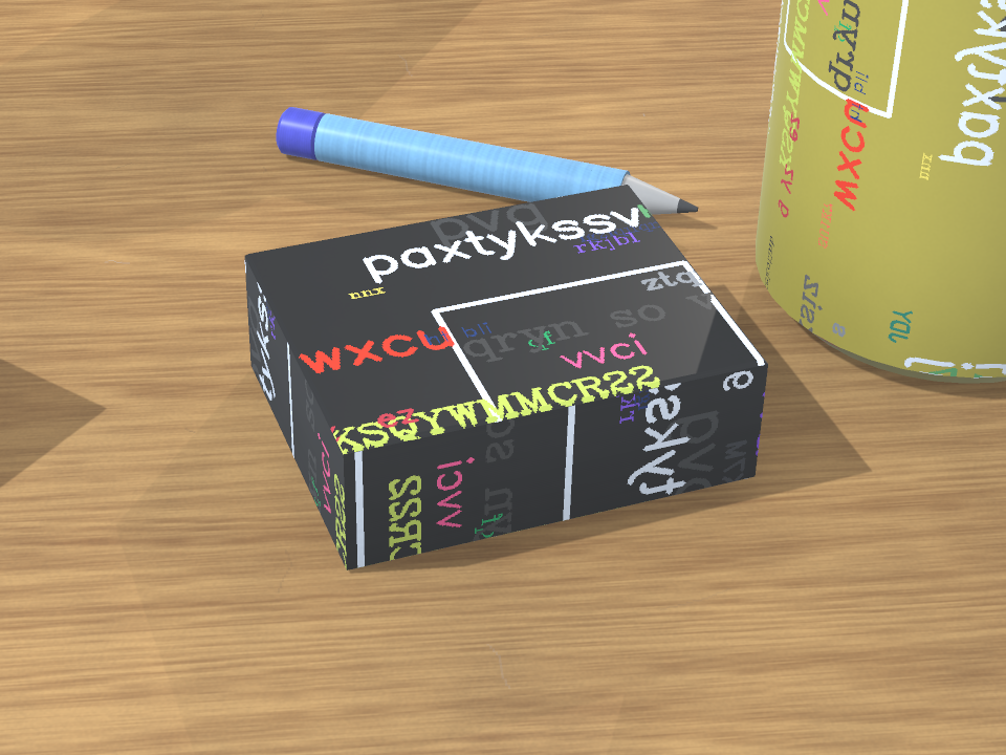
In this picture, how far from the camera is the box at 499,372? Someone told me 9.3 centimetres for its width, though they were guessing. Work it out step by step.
True size: about 9.3 cm
Edges: (275, 417), (727, 313)
Size in the image = sqrt((727 - 275)^2 + (417 - 313)^2) = 464 px
Focal length: about 2180 px
Distance = focal length * true size / size in the image = 2180 * 9.3 / 464 = 43.7 cm
